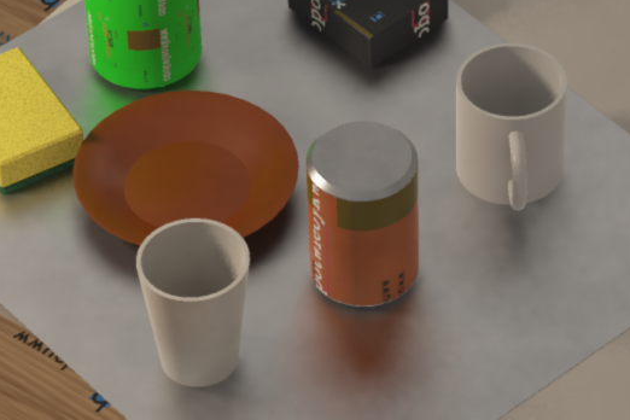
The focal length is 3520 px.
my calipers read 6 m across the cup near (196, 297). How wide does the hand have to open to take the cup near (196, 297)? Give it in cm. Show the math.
6 m can't be right, so I'll go by the picture.
Distance from the camera: about 226.4 cm
Endpoints: (146, 302), (244, 302)
Size in the image = 244 - 146 = 98 px
True size = distance from the camera * size in the image / focal length = 226.4 * 98 / 3520 = 6.3 cm
